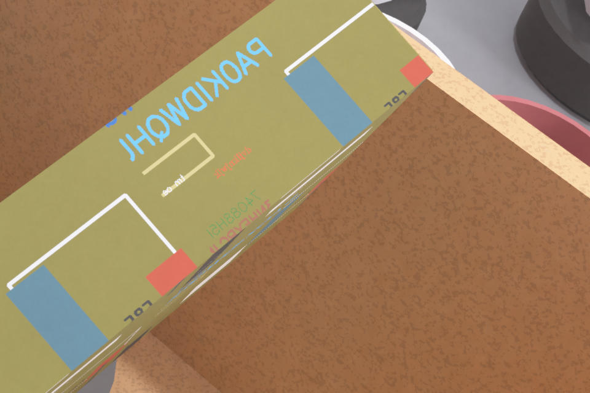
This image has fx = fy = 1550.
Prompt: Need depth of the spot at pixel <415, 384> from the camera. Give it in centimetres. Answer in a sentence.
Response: The camera sees the spot at pixel <415, 384> at a depth of 51.2 cm.

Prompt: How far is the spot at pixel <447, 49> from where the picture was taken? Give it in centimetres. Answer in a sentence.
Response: The spot at pixel <447, 49> is at a depth of 79 cm.

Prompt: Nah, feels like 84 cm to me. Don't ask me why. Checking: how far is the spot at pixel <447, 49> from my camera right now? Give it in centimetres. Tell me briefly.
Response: The spot at pixel <447, 49> sits 79 cm from the camera.

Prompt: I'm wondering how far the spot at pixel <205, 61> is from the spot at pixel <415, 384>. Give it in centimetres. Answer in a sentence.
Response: The segment joining the spot at pixel <415, 384> and the spot at pixel <205, 61> has a length of 20 cm.

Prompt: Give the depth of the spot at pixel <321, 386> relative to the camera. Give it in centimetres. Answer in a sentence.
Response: The spot at pixel <321, 386> has a depth from the camera of 53.8 cm.

